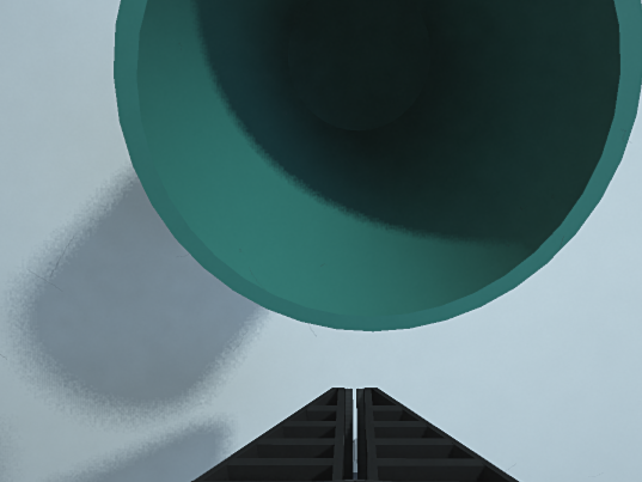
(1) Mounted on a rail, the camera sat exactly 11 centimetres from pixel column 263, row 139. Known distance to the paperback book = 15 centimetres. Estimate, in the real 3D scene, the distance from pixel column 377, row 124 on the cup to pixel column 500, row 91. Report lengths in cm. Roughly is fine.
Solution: ~6 centimetres
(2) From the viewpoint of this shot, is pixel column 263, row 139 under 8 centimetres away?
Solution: nope
